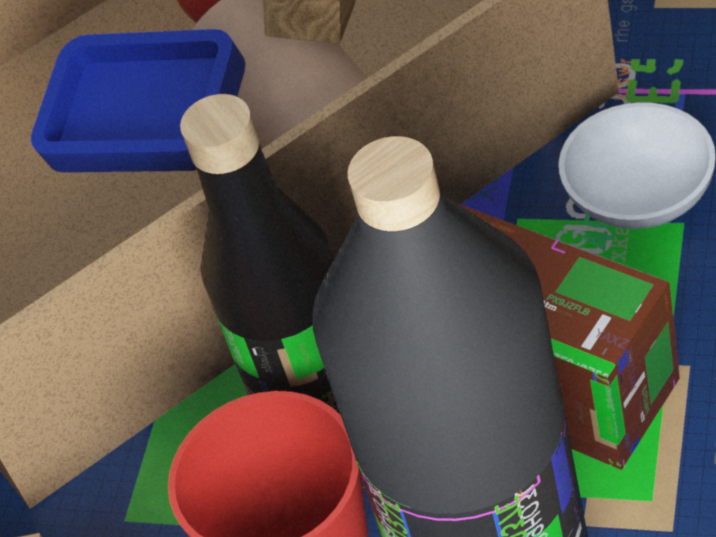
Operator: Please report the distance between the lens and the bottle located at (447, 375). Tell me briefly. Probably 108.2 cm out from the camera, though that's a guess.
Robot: Seen from the camera, the bottle located at (447, 375) lies at a depth of 70.7 cm.
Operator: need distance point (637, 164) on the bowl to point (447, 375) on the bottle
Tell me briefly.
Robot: From point (637, 164) on the bowl to point (447, 375) on the bottle it is 39 cm.
